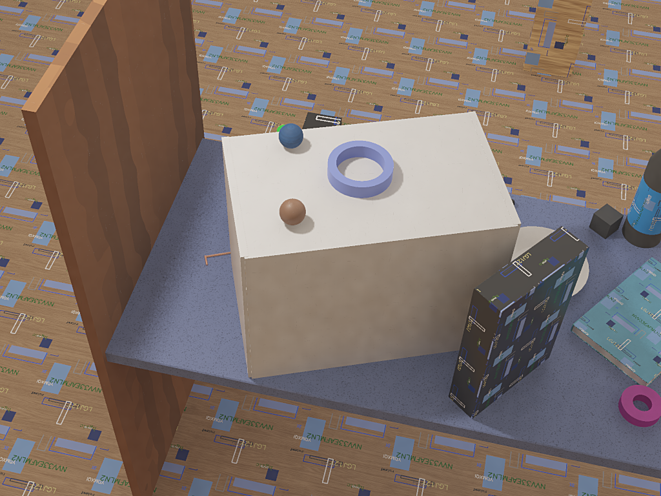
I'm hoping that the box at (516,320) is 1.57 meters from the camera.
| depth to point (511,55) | 3.19 meters |
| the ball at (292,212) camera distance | 1.4 meters |
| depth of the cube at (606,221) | 1.83 meters |
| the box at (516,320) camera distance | 1.42 meters |
